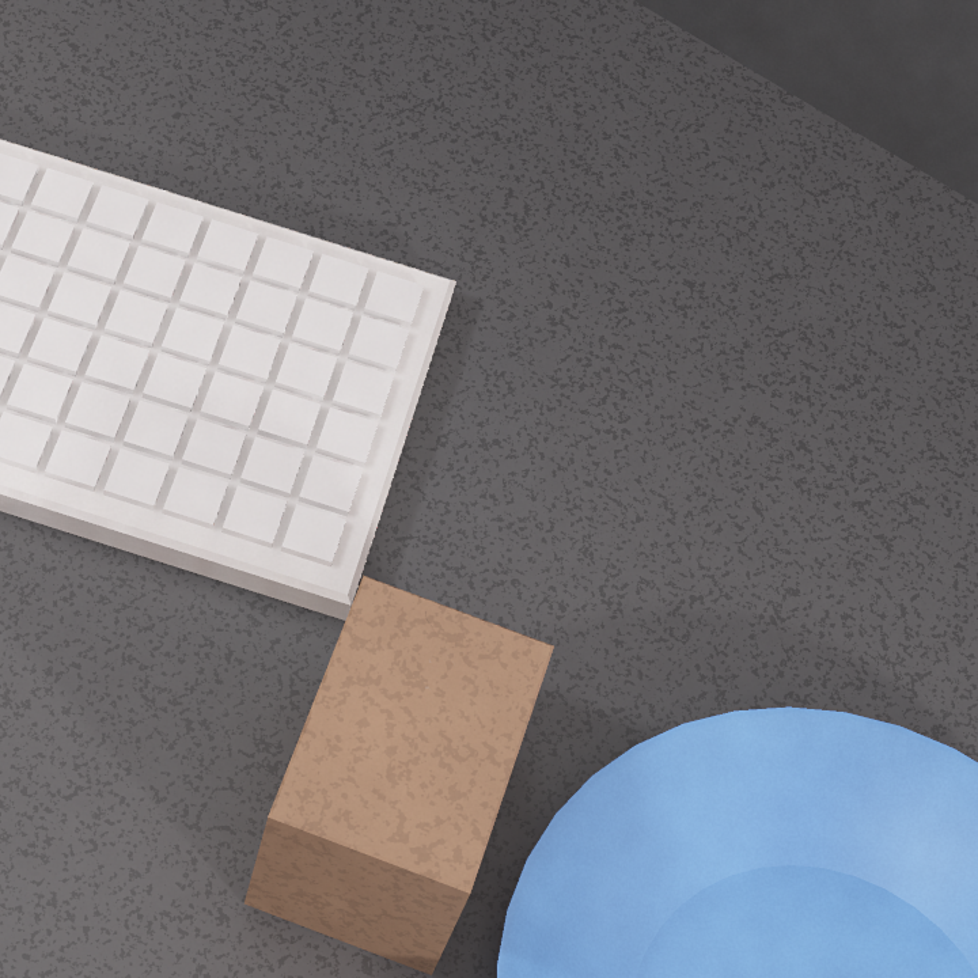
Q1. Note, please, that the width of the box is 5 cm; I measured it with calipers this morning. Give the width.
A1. 5 cm.

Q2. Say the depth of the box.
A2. Roughly 59.4 cm.

